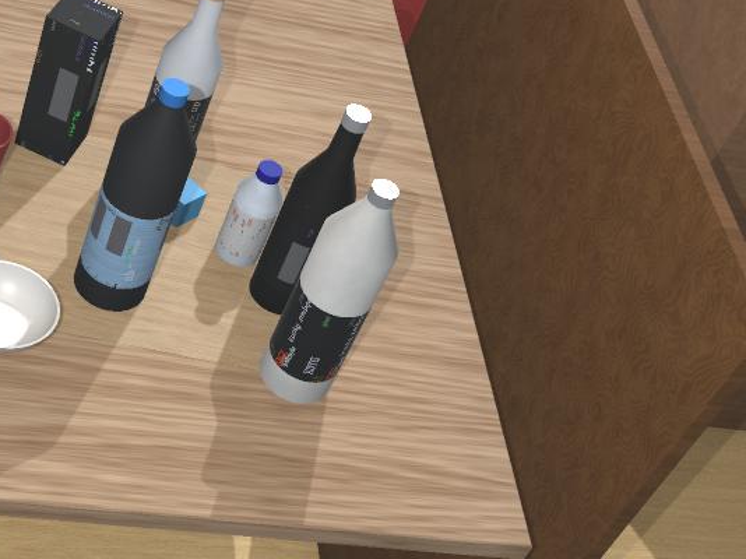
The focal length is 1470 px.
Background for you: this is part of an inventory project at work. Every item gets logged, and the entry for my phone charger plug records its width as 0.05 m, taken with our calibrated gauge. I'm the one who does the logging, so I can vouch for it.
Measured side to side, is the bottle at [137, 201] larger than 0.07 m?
yes
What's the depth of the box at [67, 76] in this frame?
approx. 1.79 m
